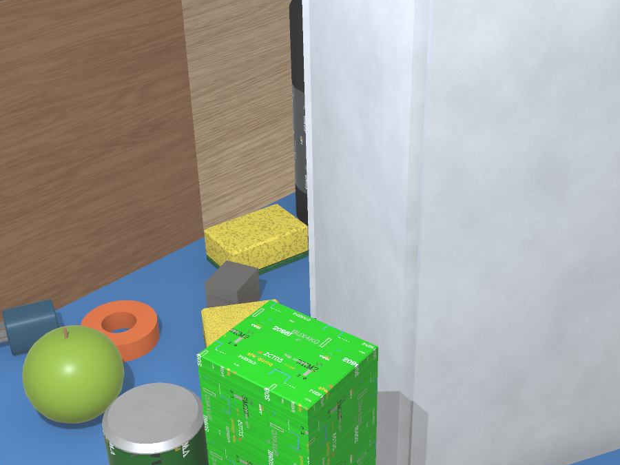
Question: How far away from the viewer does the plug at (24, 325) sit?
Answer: Around 84.2 centimeters.

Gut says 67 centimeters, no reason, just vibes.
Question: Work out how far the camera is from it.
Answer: Around 84.2 centimeters.

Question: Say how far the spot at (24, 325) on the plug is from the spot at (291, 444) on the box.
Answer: Around 39.7 centimeters.

